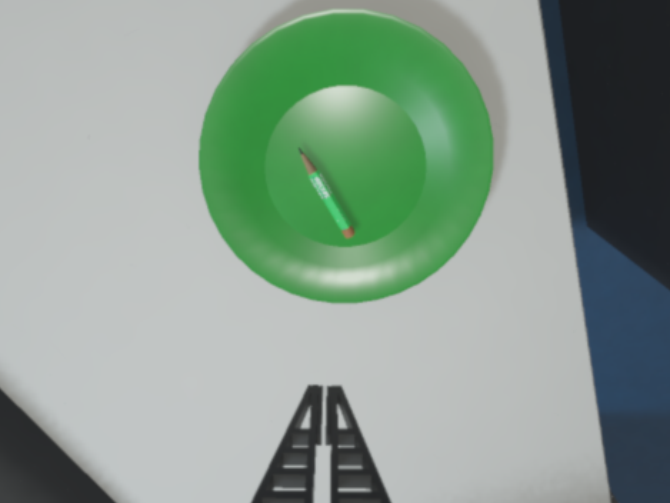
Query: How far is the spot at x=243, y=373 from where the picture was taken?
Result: 49.4 cm.
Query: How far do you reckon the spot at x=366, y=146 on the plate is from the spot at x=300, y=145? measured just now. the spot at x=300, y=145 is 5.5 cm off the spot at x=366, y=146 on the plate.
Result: 5.5 cm.
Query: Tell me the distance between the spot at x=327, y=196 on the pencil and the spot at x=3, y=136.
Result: 27.4 cm.
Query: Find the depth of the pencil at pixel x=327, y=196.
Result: 39.3 cm.
